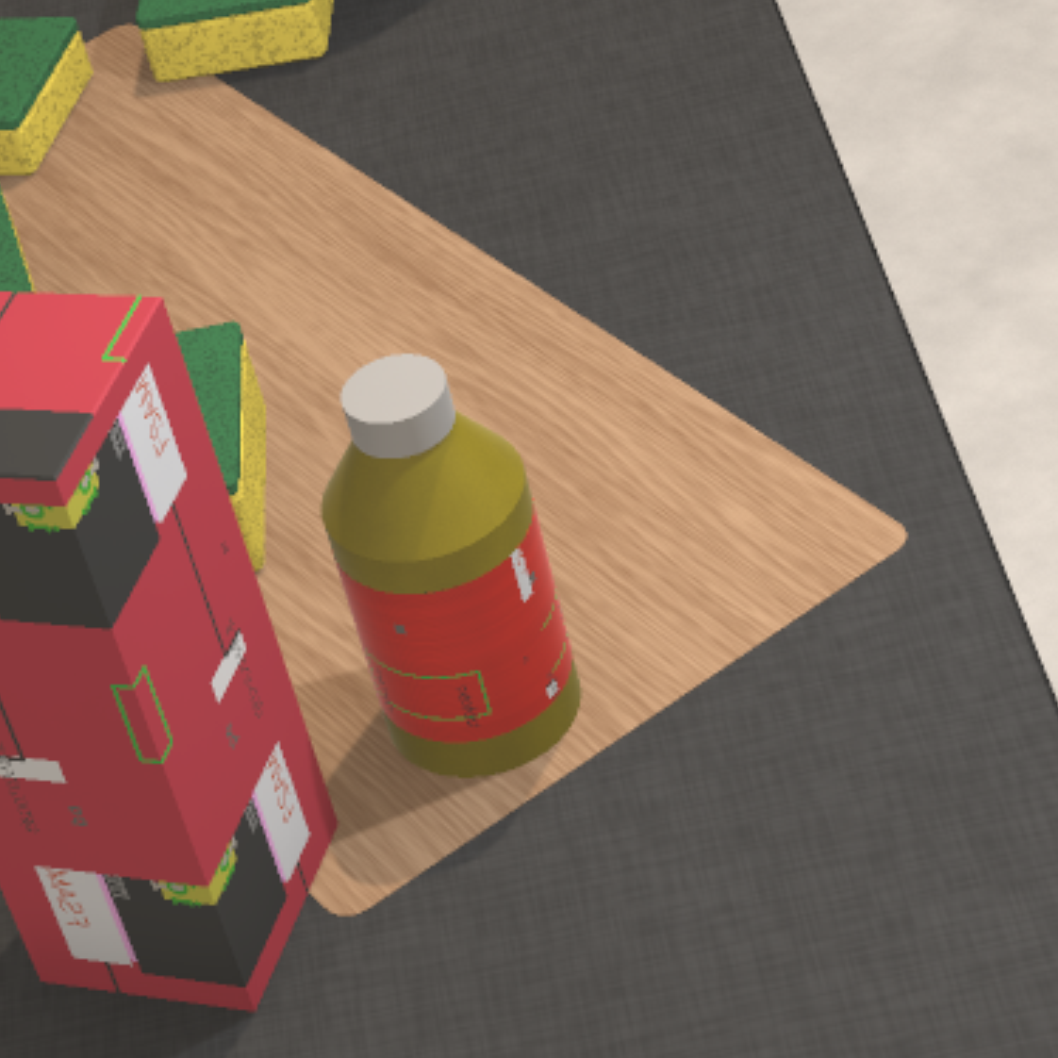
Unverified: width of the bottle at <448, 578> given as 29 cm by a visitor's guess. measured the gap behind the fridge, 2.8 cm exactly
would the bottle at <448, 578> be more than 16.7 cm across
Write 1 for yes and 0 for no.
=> 0
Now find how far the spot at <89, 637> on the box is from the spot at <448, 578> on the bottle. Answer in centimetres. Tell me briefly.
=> Around 13 cm.
